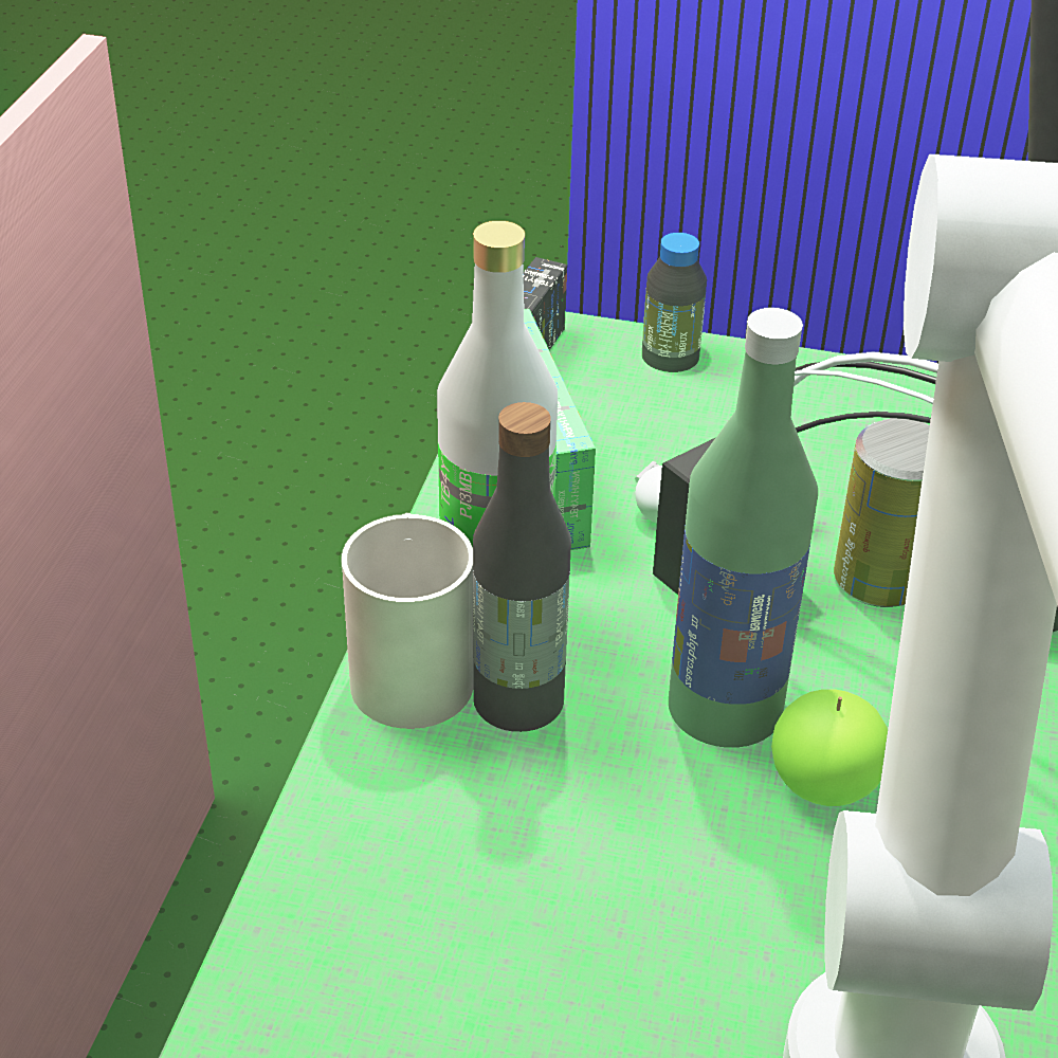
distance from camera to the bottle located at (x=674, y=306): 142.3 cm
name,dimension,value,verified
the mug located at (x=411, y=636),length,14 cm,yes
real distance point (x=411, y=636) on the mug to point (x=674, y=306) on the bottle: 44.8 cm
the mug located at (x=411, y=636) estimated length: 14 cm
